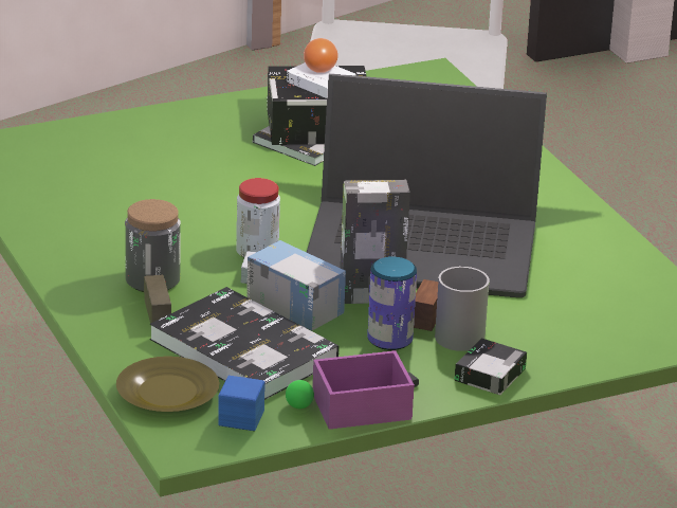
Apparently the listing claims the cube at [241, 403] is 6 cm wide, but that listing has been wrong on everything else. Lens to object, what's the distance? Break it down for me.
Physical size ≈ 6.3 cm
Edges: (219, 400), (263, 406)
Apparent size = √((263 - 219)² + (406 - 400)²) = 44 px
Focal length ≈ 2500 px
Distance = focal length · physical size / apparent size = 2500 · 6.3 / 44 = 358.0 cm
